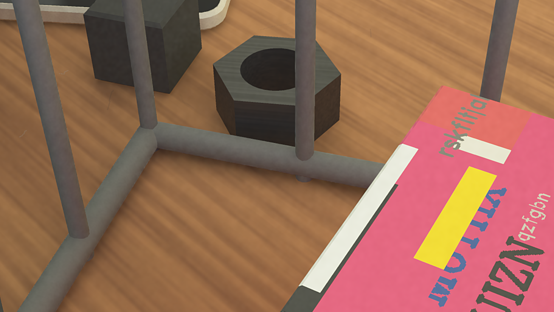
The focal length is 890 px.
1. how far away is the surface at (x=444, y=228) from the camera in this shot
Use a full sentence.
Seen from the camera, the surface at (x=444, y=228) lies at a depth of 174 mm.
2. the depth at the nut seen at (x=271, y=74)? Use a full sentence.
Seen from the camera, the nut seen at (x=271, y=74) lies at a depth of 322 mm.
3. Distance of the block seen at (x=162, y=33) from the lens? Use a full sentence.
The block seen at (x=162, y=33) has a depth from the camera of 310 mm.
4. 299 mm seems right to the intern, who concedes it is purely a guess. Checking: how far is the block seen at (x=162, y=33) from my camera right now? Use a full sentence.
The block seen at (x=162, y=33) has a depth from the camera of 310 mm.
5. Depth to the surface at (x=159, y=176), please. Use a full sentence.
Relative to the camera, the surface at (x=159, y=176) sits at a depth of 296 mm.
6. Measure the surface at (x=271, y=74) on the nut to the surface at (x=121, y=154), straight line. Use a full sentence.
The Euclidean distance from the surface at (x=271, y=74) on the nut to the surface at (x=121, y=154) measures 65 mm.
